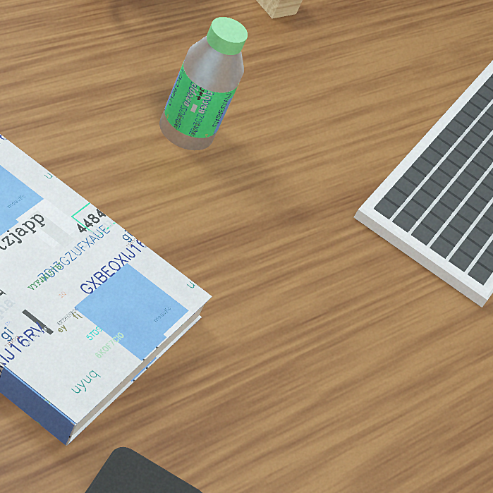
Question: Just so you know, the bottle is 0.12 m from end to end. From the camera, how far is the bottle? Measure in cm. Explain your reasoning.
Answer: True size ≈ 12.0 cm (from the question)
Opposite edges: (179, 146), (233, 19)
Apparent size = √((233 − 179)² + (146 − 19)²) = 138 px
Focal length ≈ 1360 px
Distance from the camera = focal length × true size / apparent size = 1360 × 12.0 / 138 = 118.3 cm
